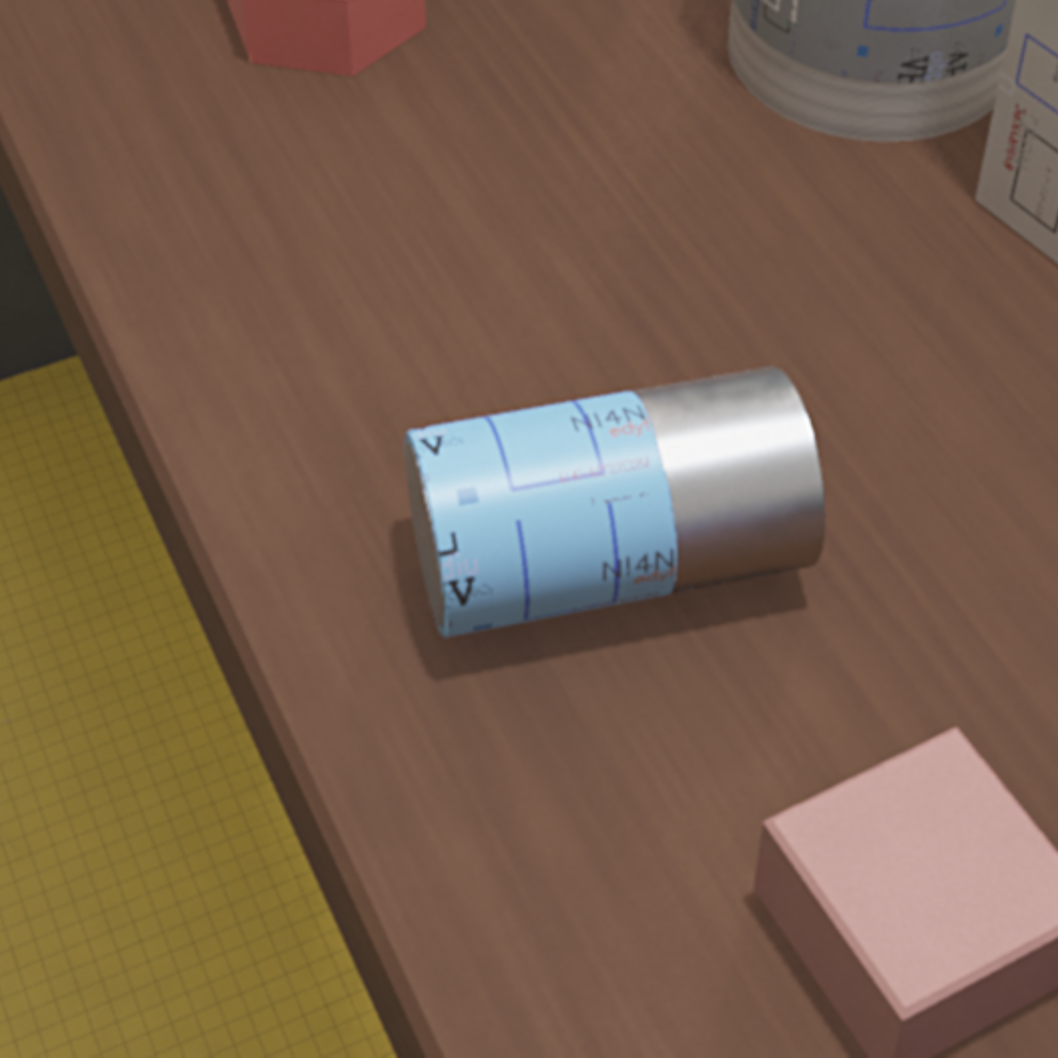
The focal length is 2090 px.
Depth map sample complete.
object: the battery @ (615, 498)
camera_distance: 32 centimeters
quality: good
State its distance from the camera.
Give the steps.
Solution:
Depth = 32.0 cm (given)
There's nothing to calculate: the depth is 32.0 cm.
